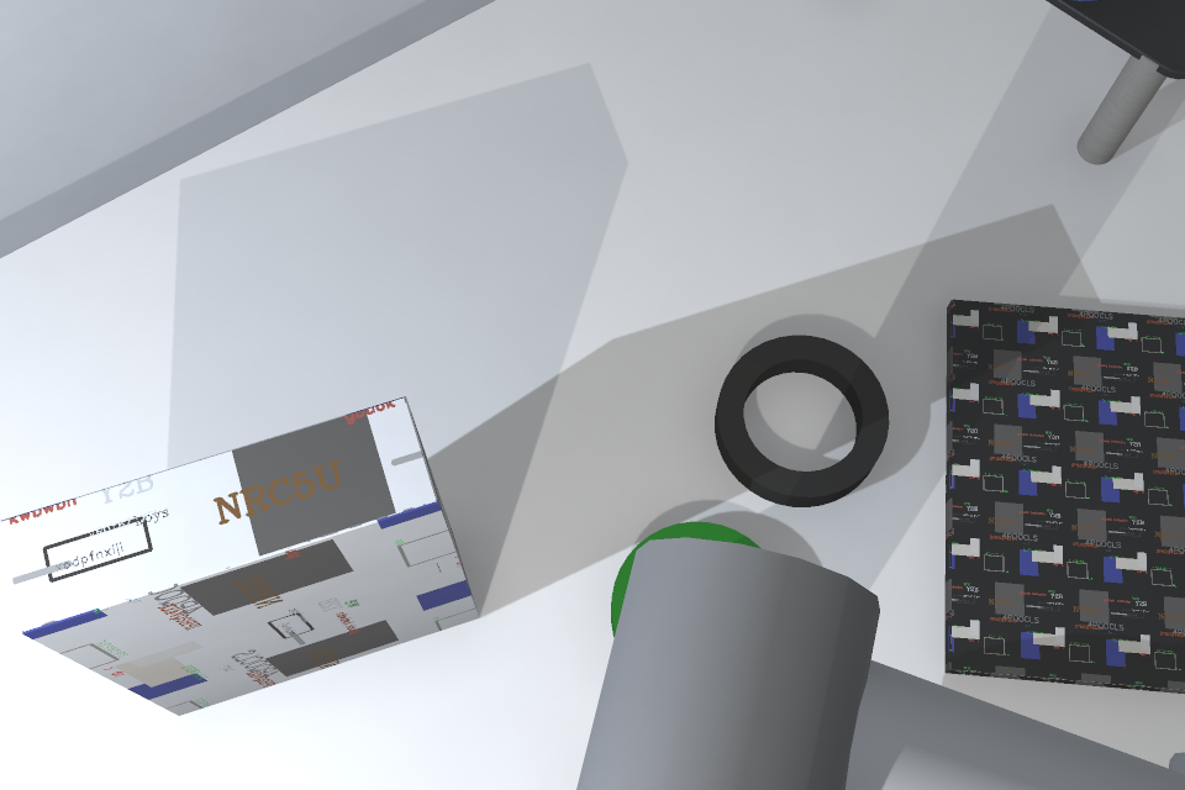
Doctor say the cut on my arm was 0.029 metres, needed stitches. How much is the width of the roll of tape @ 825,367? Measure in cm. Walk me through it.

Distance from the camera ≈ 94.6 cm
Endpoints: (726, 376), (873, 464)
Span in the image = √((873 - 726)² + (464 - 376)²) = 171 px
Focal length ≈ 1480 px
True span = distance from the camera · span in the image / focal length = 94.6 · 171 / 1480 = 10.9 cm
